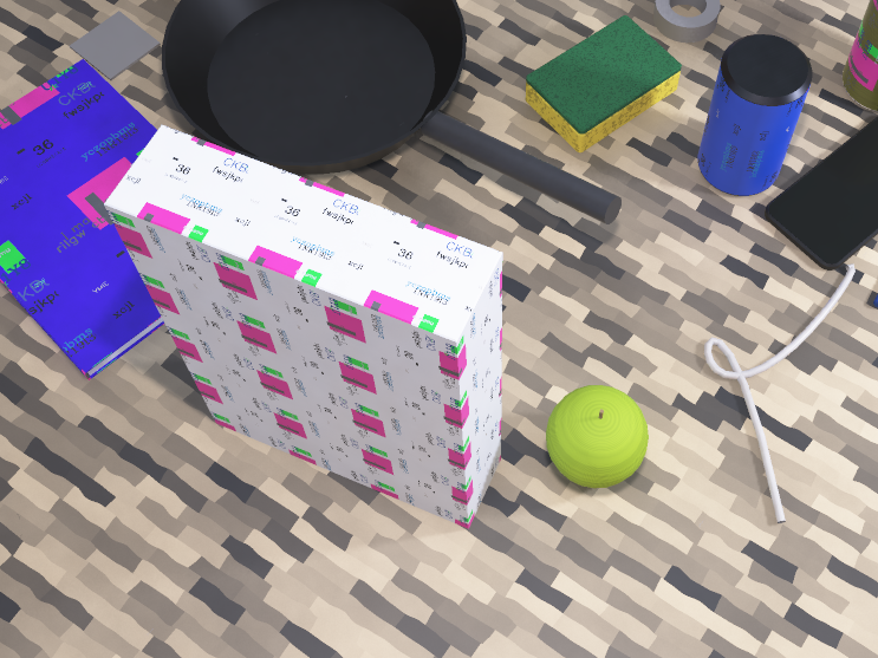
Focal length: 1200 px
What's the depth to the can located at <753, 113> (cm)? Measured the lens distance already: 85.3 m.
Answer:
That 85.3 m doesn't fit this picture. I'd estimate 85.3 centimetres.
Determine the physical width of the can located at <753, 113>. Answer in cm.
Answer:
Roughly 6.3 centimetres.
